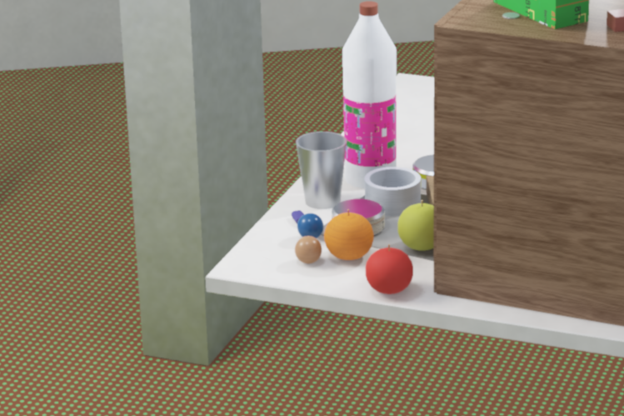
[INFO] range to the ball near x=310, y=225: 10.2 ft
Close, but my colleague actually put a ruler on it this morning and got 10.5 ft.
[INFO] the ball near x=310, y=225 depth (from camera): 10.5 ft
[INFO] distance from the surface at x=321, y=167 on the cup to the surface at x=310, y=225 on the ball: 0.4 ft
